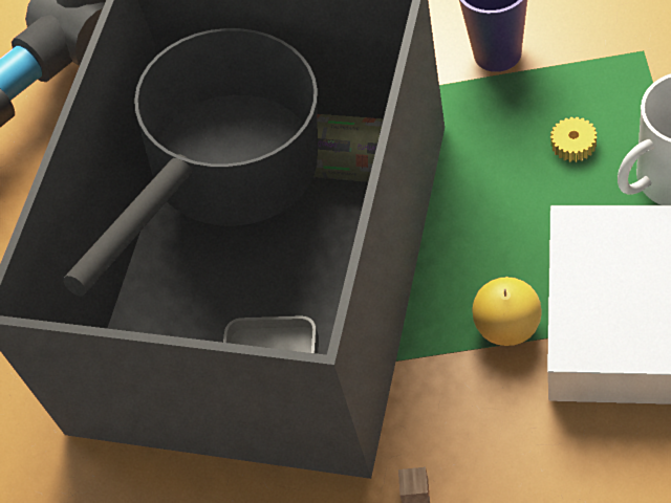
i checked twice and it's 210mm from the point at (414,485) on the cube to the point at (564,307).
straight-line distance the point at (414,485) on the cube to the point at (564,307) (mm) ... 210
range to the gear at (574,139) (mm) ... 1324
